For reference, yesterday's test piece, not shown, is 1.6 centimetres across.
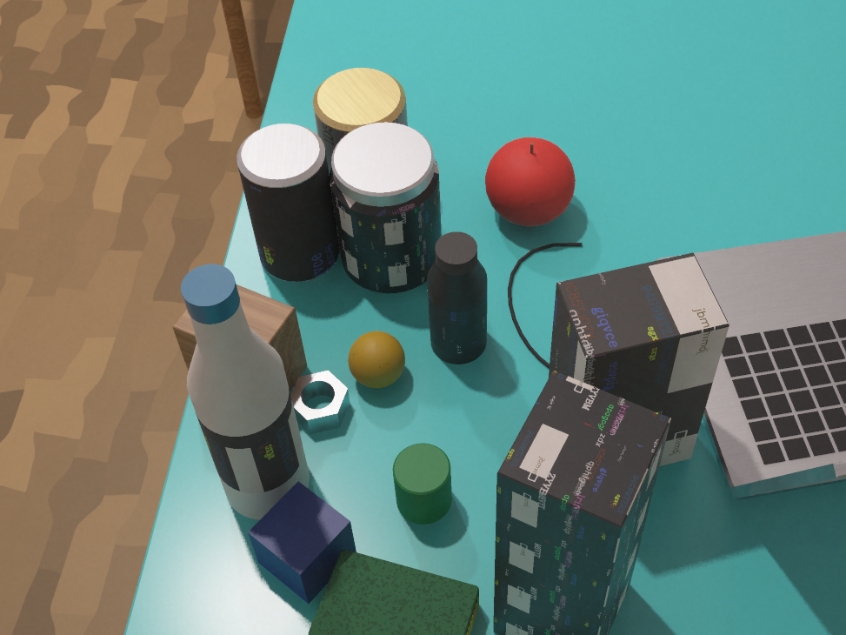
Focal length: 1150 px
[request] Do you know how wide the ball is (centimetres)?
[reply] 4.2 centimetres
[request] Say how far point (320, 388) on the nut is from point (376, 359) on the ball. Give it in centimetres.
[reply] 5.3 centimetres
